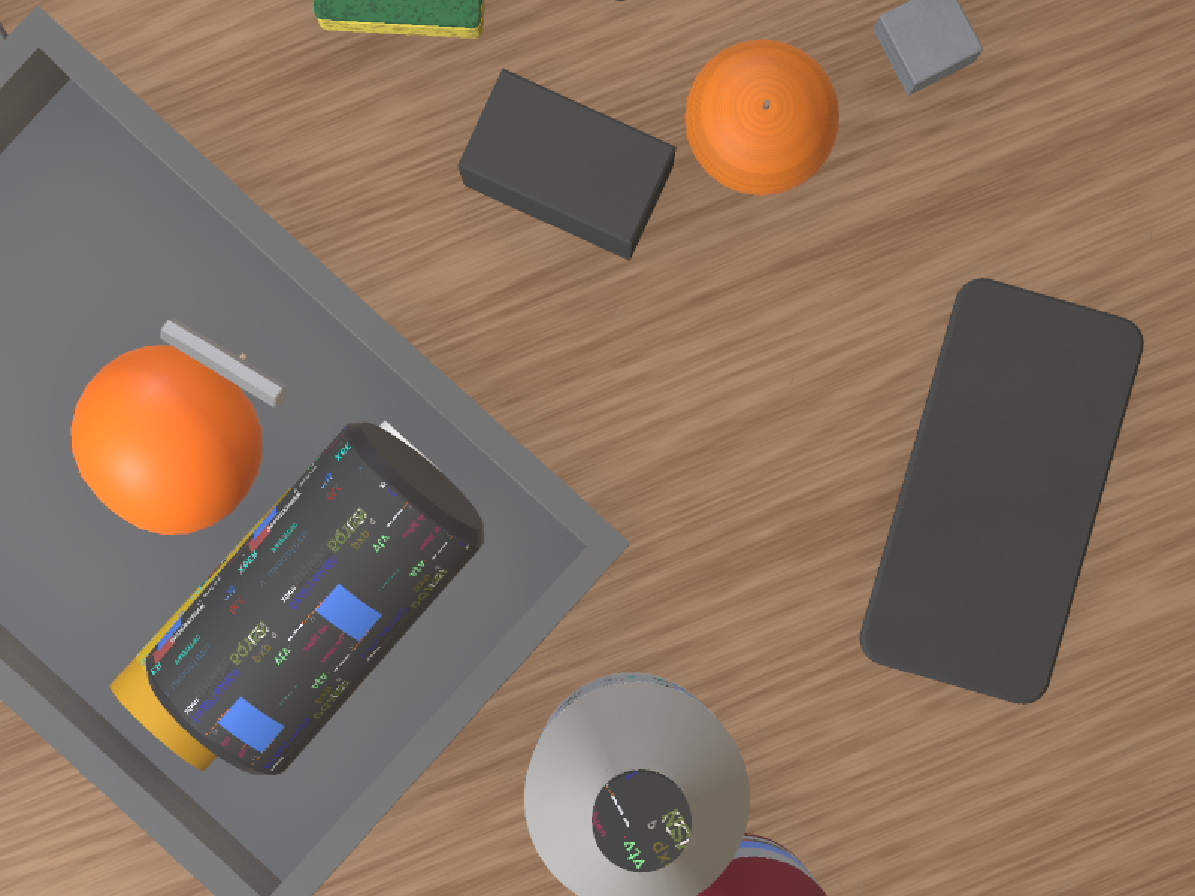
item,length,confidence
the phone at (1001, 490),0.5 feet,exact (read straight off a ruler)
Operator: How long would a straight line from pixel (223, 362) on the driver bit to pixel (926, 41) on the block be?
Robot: Straight line: 1 foot.
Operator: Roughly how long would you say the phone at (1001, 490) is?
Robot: The answer is 0.5 feet.
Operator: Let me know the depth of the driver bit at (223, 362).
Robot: The depth is 3.8 feet.
